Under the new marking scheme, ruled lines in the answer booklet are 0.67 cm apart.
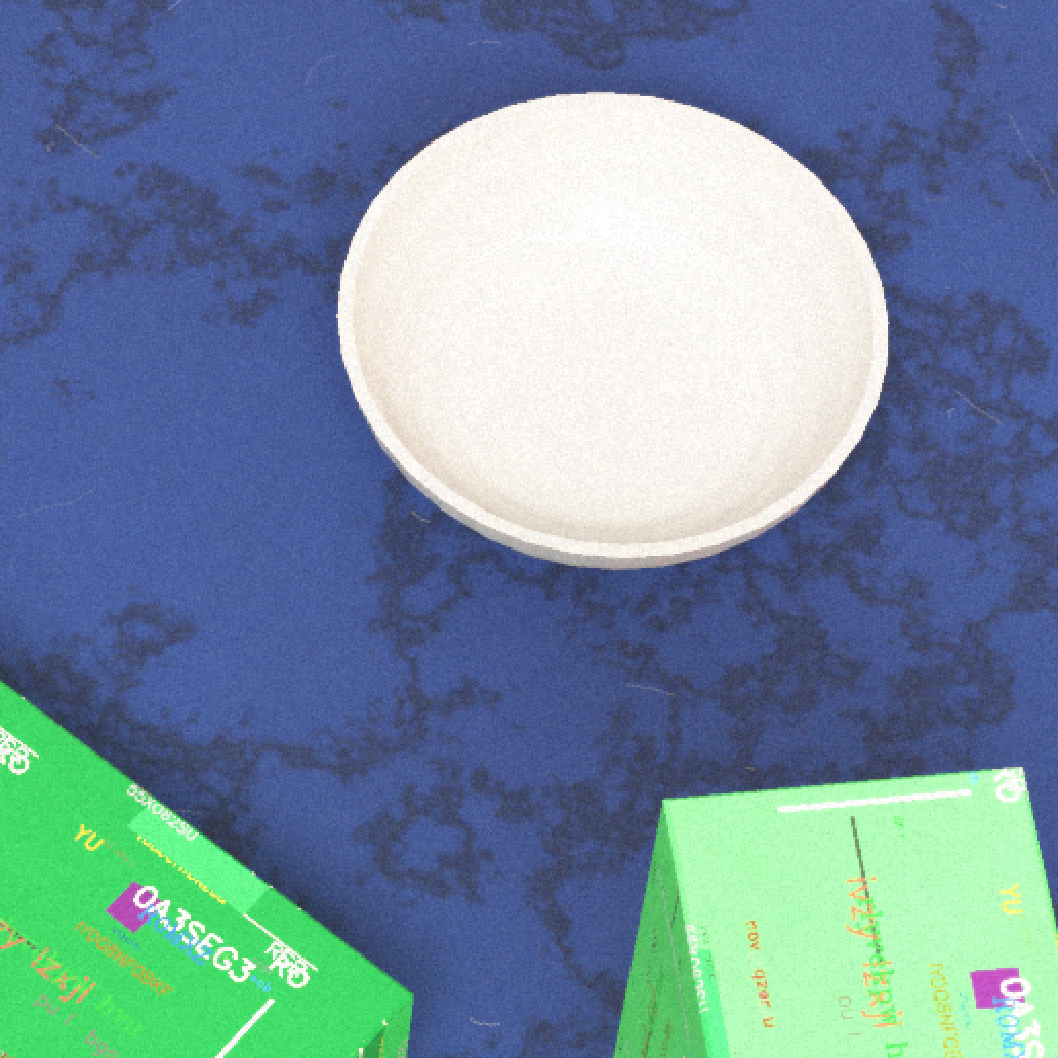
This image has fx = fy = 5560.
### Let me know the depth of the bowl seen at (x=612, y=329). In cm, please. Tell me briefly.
122 cm.

